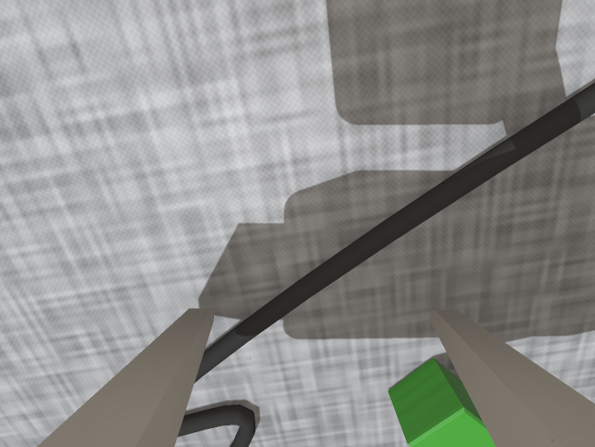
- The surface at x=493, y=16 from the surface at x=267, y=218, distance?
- approx 76 millimetres
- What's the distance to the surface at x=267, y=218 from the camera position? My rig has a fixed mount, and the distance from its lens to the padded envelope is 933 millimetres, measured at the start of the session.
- It's about 81 millimetres away.
